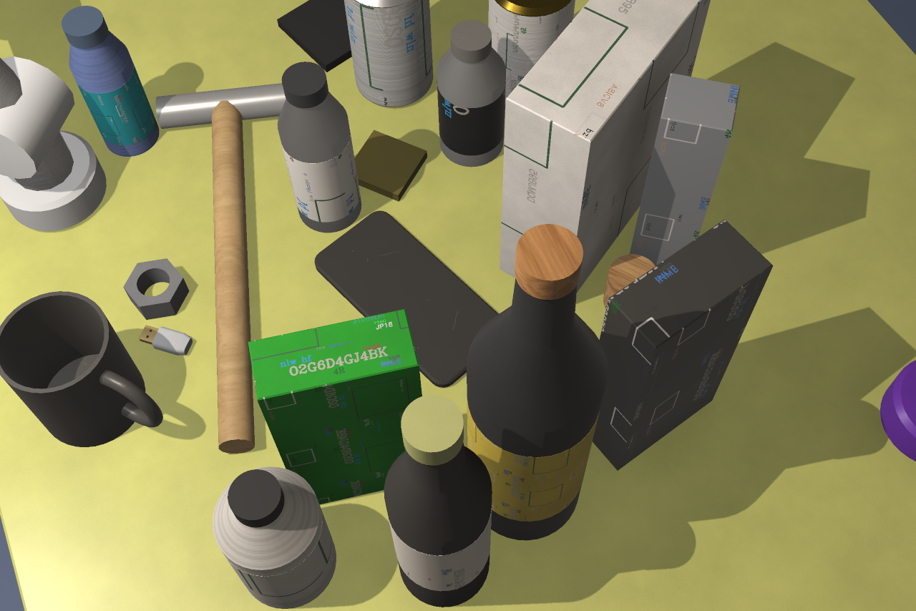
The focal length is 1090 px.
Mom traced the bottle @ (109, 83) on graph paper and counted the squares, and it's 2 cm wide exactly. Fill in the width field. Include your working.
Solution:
Real size = 2.0 cm (as stated)
No estimate is needed, so the answer is 2.0 cm.
